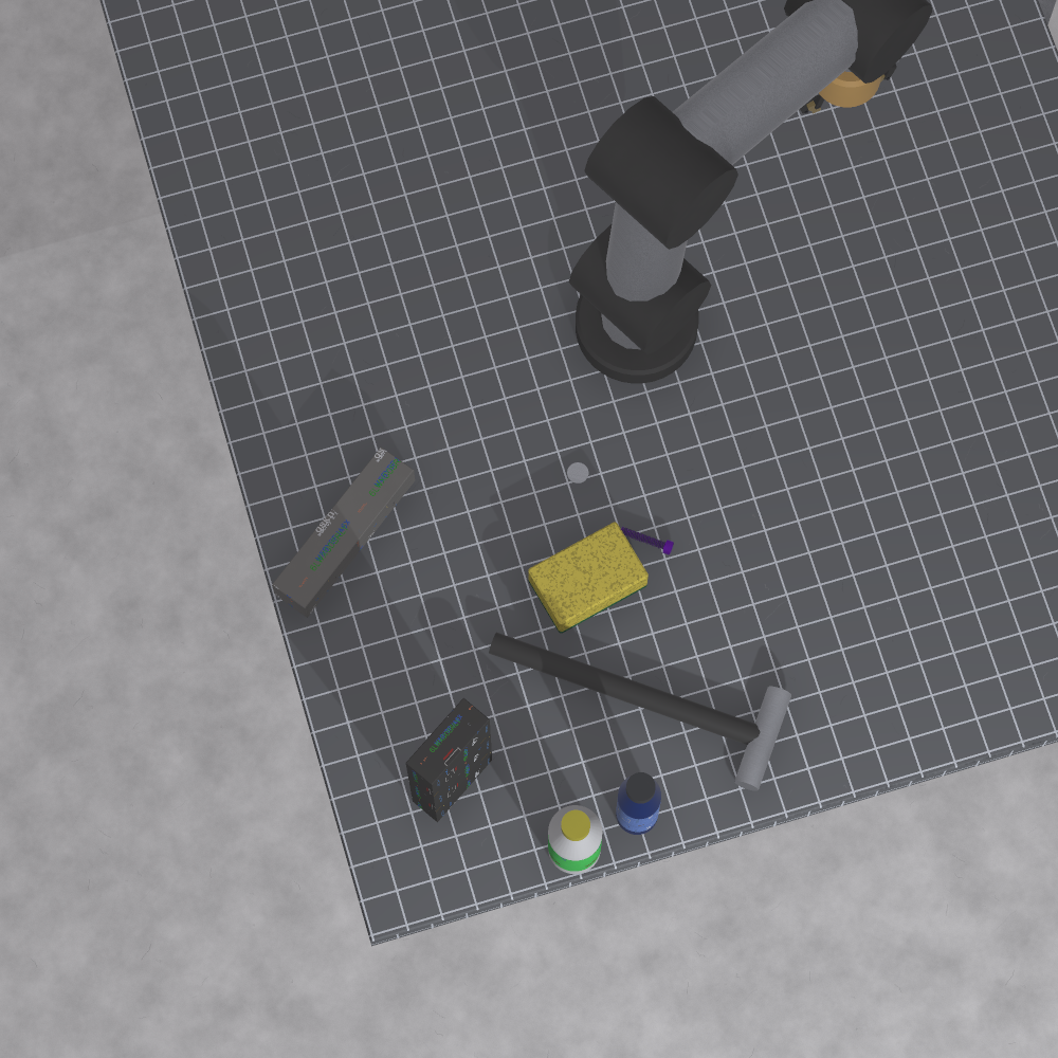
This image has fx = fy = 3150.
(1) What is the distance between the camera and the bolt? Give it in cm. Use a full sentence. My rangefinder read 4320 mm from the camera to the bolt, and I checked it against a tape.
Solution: The depth of the bolt is 432cm.
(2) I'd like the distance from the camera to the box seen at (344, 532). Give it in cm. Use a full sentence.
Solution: The box seen at (344, 532) is at a depth of 429cm.
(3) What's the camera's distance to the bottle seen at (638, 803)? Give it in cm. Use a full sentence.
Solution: The bottle seen at (638, 803) has a depth from the camera of 407cm.
